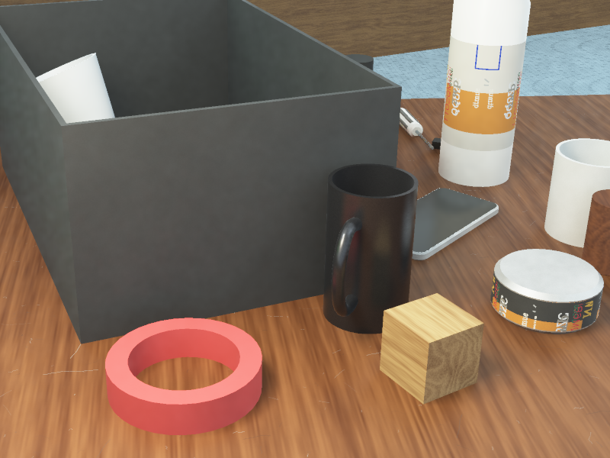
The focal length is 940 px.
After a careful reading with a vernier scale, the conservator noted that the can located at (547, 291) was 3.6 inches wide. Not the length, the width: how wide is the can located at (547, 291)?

3.6 inches

